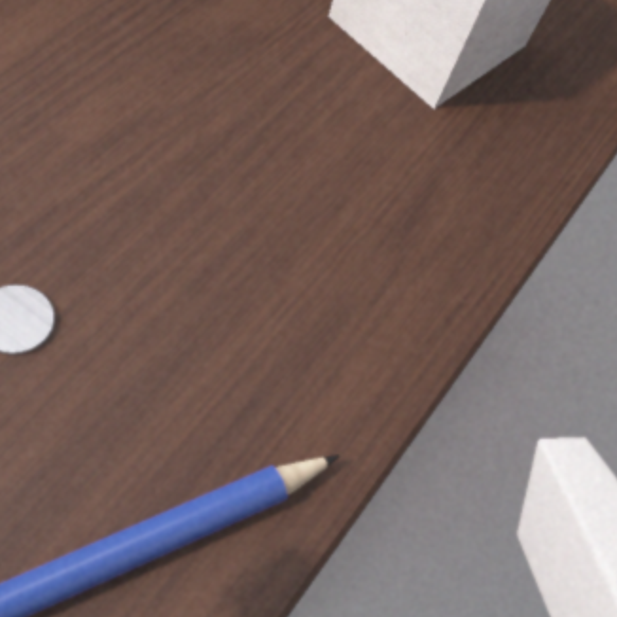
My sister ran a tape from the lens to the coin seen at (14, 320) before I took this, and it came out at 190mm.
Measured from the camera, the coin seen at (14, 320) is 190mm away.
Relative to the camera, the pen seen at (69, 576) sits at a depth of 157mm.
